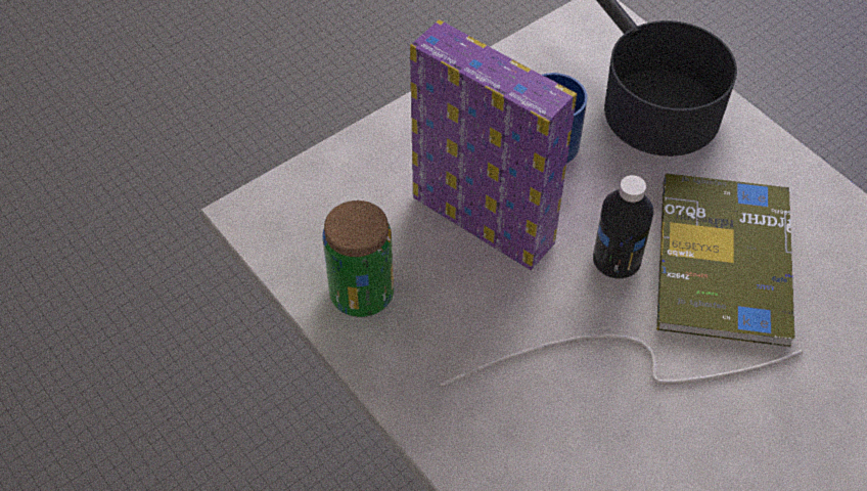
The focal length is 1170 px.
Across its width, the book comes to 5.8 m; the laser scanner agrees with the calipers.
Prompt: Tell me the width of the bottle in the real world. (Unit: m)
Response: Just about 0.06 m.

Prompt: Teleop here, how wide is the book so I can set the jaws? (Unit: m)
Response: I think there's been a mix-up: it looks like 0.17 m, not 5.8 m.

